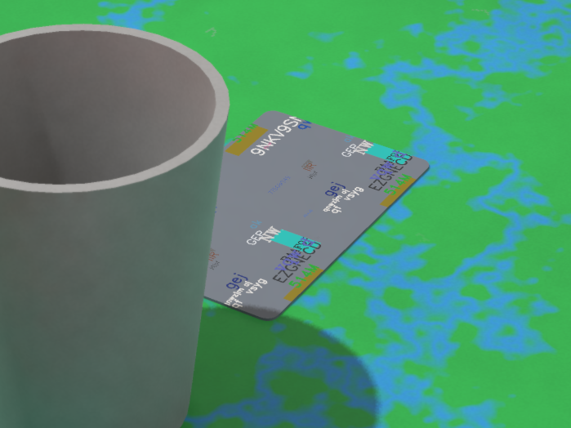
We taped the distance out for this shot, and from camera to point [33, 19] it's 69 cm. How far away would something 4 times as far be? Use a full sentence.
That comes to 276 cm.
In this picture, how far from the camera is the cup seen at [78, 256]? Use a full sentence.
The cup seen at [78, 256] is at a depth of 47.3 cm.
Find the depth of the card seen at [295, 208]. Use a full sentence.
Relative to the camera, the card seen at [295, 208] sits at a depth of 60.4 cm.
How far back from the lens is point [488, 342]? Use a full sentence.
Relative to the camera, point [488, 342] sits at a depth of 55.8 cm.
